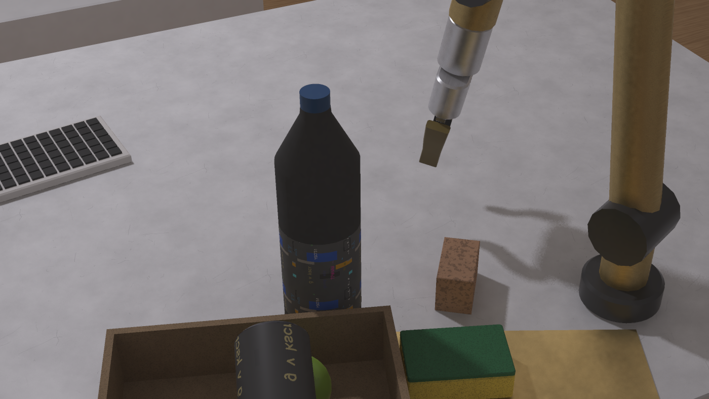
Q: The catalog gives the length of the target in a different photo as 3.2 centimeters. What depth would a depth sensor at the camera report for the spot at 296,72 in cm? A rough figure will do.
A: Around 164 centimeters
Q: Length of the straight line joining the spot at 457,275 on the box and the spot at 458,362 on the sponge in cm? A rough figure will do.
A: Around 13 centimeters
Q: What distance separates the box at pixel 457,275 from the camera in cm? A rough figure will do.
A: Around 114 centimeters
